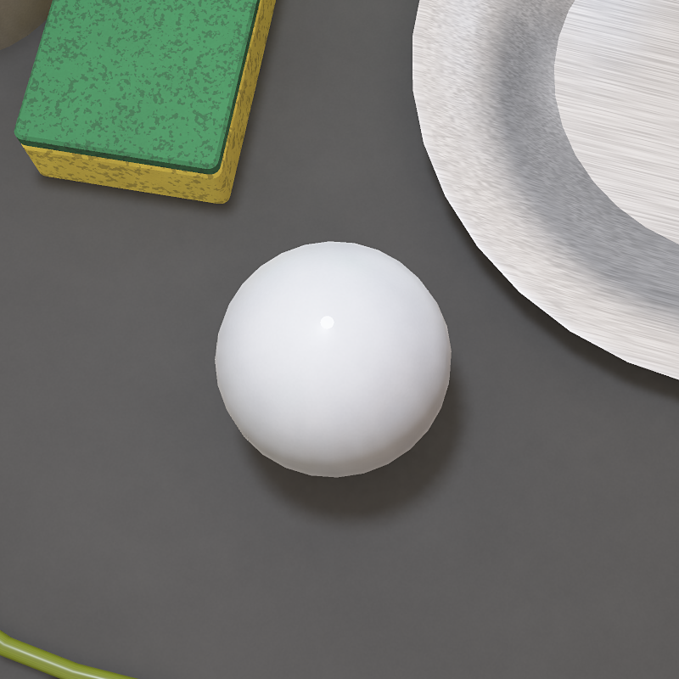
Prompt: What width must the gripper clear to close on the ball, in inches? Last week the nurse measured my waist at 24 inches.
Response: 2.5

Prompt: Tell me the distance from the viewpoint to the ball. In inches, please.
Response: 12.3

